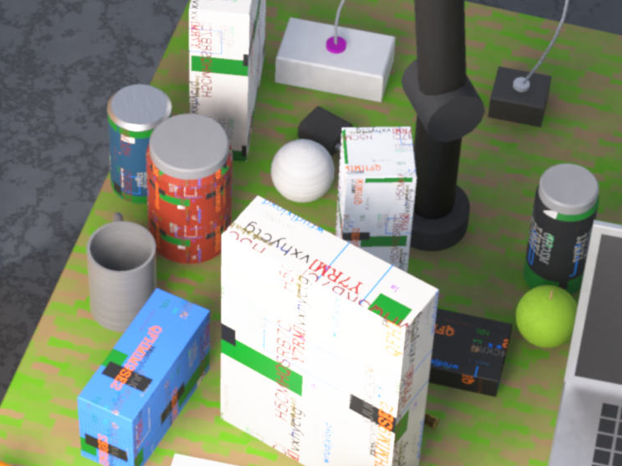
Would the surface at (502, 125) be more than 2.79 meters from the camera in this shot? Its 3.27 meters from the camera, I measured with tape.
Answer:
Yes.
